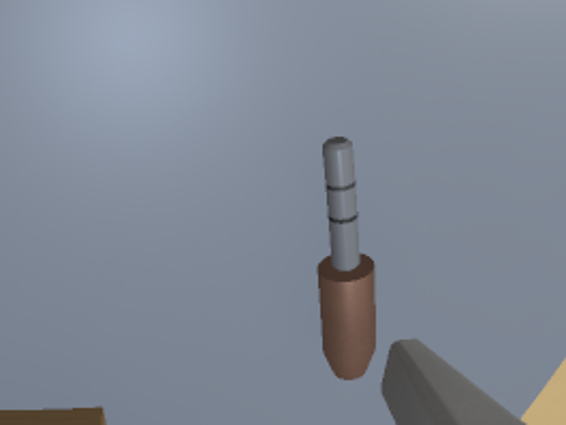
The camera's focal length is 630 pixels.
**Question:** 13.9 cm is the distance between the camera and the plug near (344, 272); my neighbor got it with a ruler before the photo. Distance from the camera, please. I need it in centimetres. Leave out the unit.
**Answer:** 13.9

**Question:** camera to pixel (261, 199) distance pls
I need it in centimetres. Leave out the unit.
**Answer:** 13.7

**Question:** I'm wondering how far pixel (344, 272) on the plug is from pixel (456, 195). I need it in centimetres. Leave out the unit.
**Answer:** 3.3

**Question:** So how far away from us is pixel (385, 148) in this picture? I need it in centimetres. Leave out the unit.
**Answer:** 13.8

